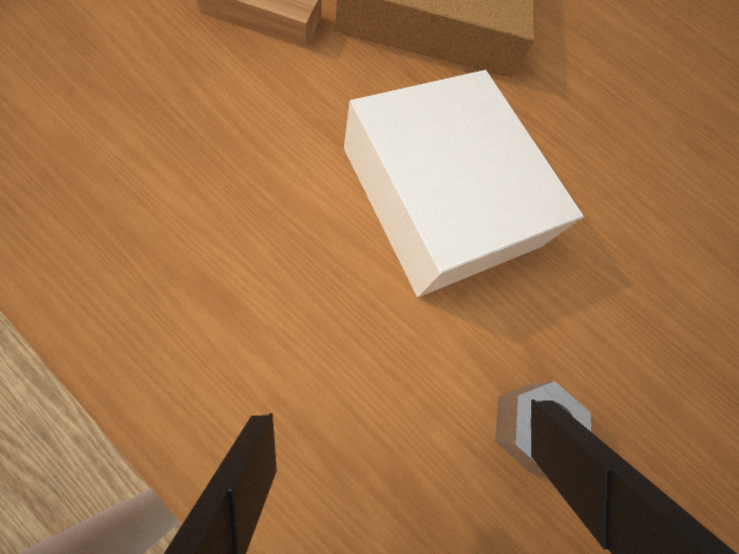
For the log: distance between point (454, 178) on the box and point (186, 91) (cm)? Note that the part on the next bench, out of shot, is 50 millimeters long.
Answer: 18.2
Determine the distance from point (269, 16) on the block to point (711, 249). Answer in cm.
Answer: 34.9
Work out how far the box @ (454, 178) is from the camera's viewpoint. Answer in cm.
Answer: 19
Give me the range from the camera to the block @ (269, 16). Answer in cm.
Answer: 24.6
